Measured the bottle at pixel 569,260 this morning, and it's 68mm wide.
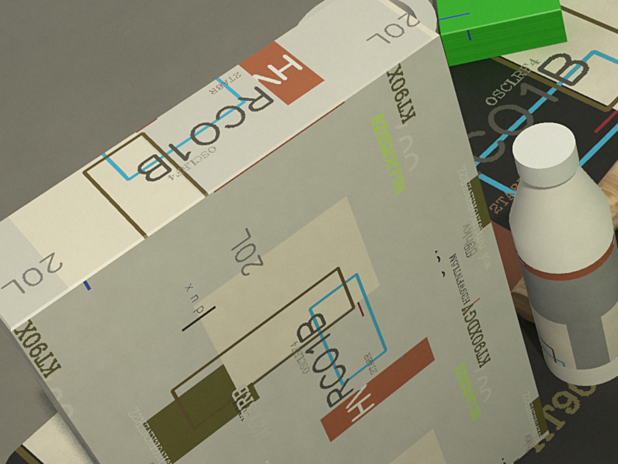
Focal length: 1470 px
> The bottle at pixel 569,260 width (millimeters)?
68mm
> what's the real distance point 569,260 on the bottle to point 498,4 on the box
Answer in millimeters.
423mm
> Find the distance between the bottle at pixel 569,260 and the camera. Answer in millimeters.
993mm
